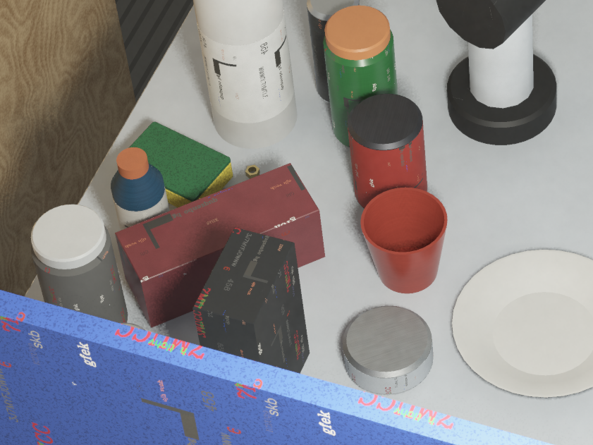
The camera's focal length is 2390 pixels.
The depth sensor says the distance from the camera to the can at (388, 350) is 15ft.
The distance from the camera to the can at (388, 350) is 15ft.
